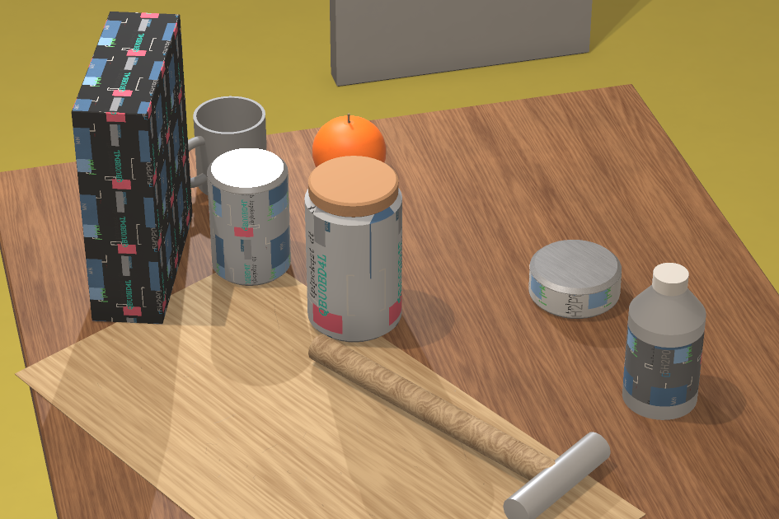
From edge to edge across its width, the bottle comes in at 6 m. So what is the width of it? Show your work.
6 m can't be right, so I'll go by the picture.
Distance ≈ 183.1 cm
Edges: (627, 337), (702, 344)
Size in pixels = √((702 - 627)² + (344 - 337)²) = 75 px
Focal length ≈ 2160 px
Real size = distance × size in pixels / focal length = 183.1 × 75 / 2160 = 6.4 cm
